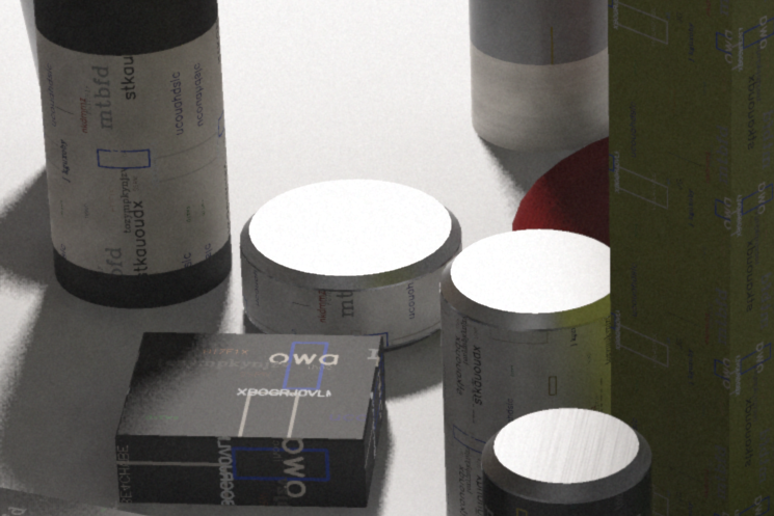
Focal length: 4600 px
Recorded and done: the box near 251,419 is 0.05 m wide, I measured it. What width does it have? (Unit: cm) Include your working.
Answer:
True span ~ 5.0 cm (as stated)
No estimate is needed, so the answer is 5.0 cm.
